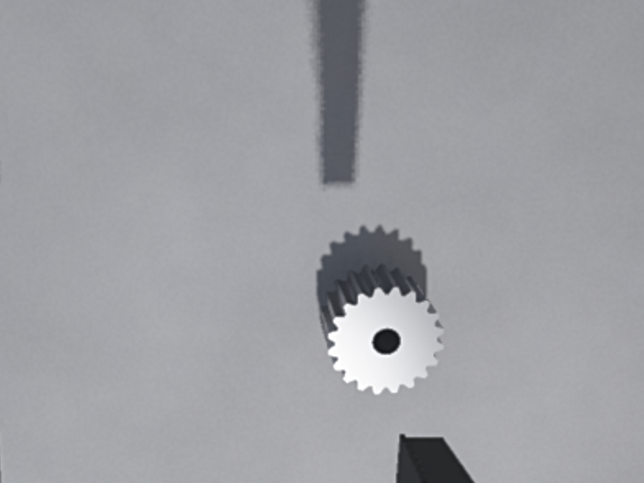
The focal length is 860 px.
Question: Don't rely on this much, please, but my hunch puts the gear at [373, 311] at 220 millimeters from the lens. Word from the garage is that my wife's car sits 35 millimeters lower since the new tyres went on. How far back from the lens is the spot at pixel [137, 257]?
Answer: 195 millimeters

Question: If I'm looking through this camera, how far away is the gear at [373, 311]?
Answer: 189 millimeters

